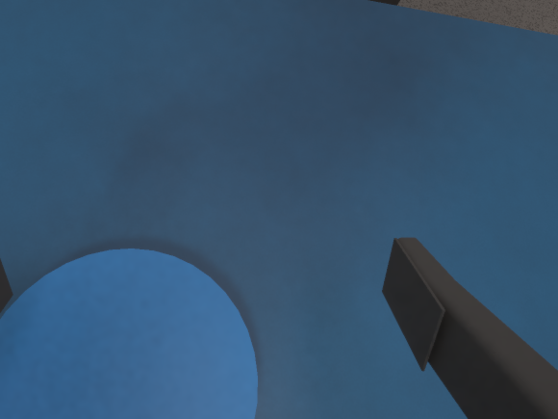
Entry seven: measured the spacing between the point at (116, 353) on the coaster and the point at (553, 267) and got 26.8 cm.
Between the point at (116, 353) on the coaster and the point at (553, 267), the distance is 26.8 cm.
